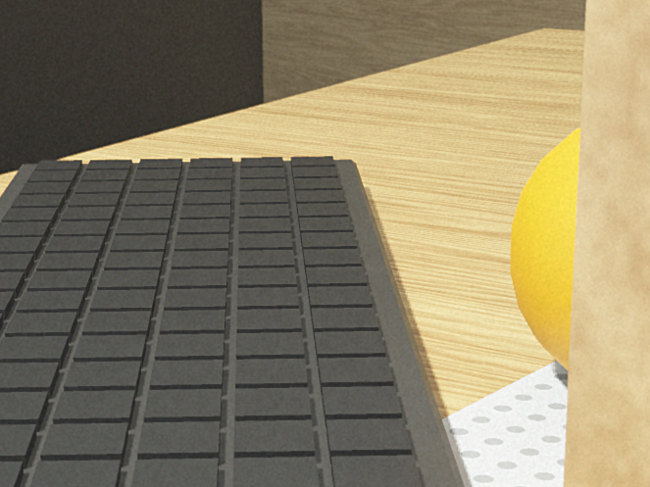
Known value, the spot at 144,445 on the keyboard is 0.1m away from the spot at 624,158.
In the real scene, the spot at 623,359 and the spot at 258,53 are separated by 3.16m, point to point.
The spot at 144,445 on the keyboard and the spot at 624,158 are 0.1m apart.
